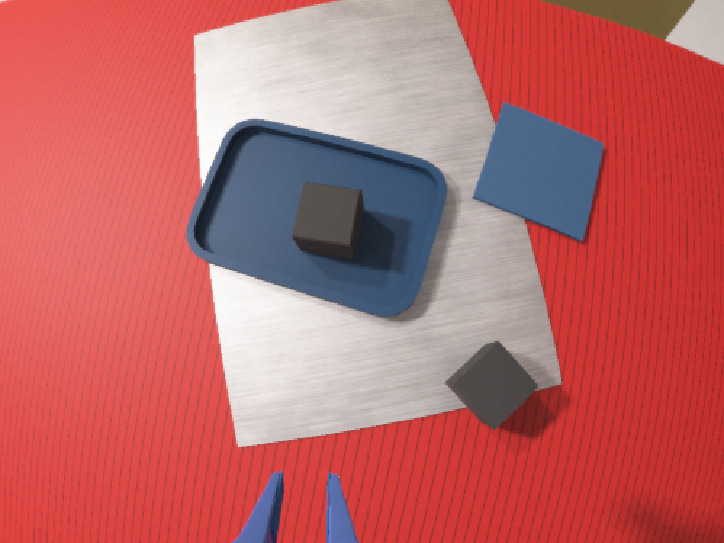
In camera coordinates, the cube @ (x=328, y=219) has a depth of 33.4 cm.
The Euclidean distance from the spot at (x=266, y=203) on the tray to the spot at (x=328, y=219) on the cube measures 7.9 cm.
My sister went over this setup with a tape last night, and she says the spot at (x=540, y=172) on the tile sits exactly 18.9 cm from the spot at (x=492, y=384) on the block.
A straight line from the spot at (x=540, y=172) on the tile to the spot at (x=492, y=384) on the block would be 18.9 cm long.
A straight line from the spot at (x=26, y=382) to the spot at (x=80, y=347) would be 8 cm long.
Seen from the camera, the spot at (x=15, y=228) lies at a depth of 40.2 cm.
